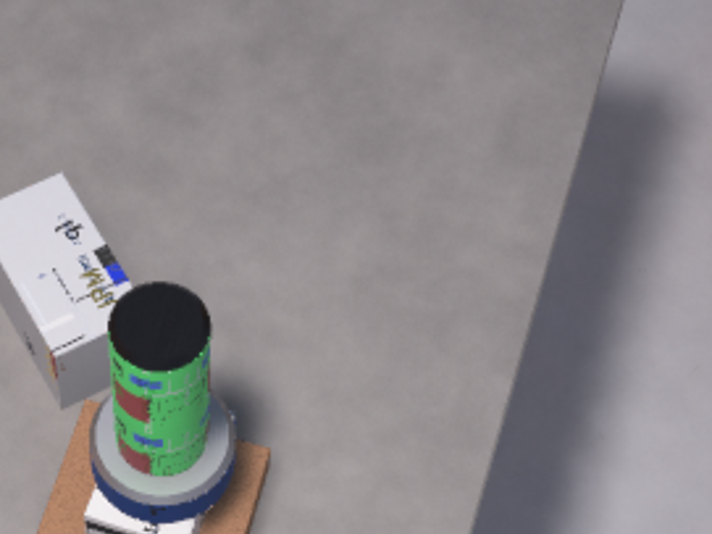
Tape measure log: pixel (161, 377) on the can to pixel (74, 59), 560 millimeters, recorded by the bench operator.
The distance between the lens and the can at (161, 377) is 1141 millimeters.
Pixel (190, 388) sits 1169 millimeters from the camera.
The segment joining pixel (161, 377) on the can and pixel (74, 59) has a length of 560 millimeters.
